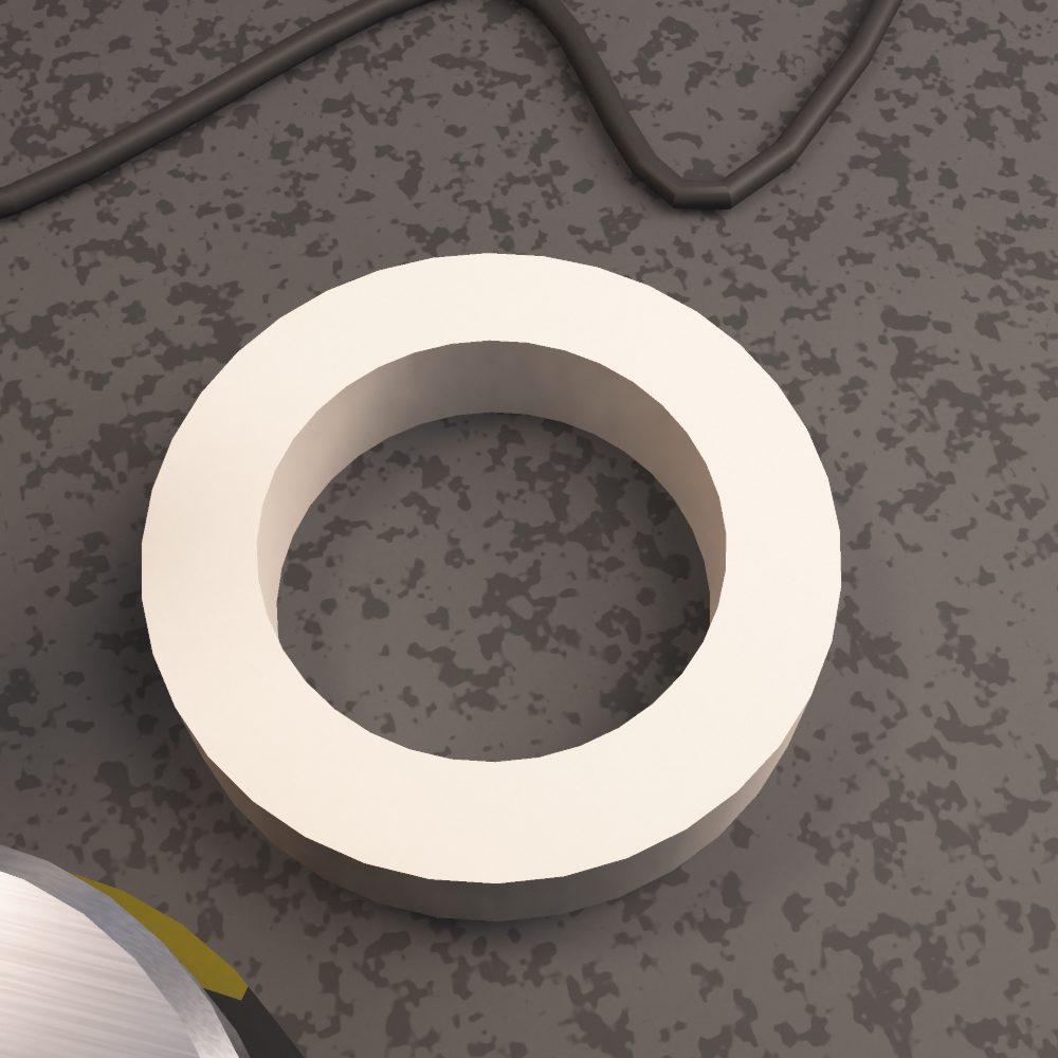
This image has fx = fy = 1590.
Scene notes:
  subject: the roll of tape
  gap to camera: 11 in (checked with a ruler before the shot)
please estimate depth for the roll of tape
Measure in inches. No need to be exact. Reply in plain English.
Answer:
11 in, going by the figure you gave.
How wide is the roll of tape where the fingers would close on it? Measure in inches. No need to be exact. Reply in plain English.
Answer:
4 in
